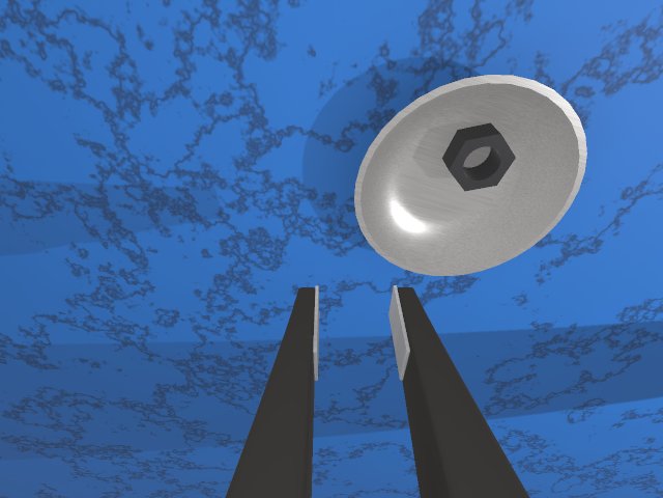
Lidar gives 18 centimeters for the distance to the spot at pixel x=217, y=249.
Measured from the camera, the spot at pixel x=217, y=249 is 18 centimeters away.
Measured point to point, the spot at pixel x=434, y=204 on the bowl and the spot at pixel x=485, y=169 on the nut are 2.6 centimeters apart.
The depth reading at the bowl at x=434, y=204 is 15.8 centimeters.
